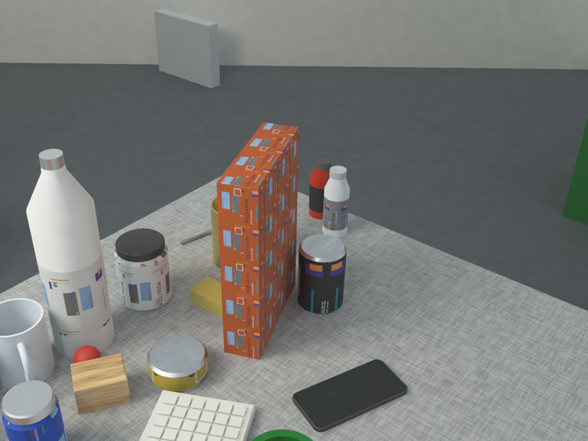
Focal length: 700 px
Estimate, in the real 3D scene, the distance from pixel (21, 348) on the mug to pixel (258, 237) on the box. About 345 millimetres apart.
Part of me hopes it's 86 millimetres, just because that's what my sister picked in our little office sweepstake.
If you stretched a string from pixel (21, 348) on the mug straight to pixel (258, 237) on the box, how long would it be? Looks like 345 millimetres.
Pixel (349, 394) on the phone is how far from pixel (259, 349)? I get 145 millimetres.
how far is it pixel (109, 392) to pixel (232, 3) It's about 3519 millimetres.
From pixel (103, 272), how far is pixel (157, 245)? Close to 110 millimetres.
